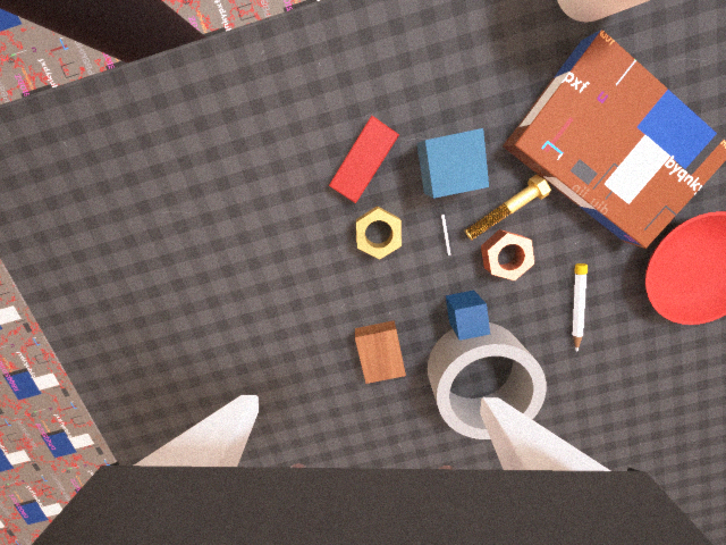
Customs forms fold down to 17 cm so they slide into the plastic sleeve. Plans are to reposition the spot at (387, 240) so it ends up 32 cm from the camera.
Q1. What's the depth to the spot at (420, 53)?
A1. Roughly 30.5 cm

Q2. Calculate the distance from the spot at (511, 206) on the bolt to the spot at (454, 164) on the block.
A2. Roughly 7.4 cm

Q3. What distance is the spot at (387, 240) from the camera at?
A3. Roughly 34.5 cm

